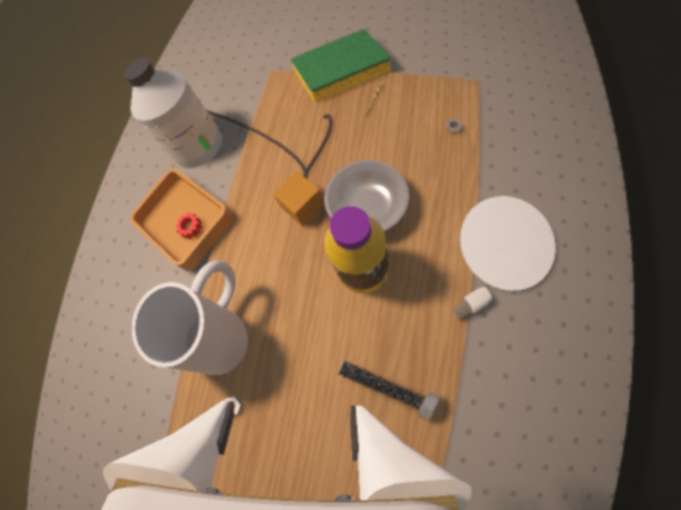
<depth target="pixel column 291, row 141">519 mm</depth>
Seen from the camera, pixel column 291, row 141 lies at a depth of 519 mm.
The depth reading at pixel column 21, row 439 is 1251 mm.
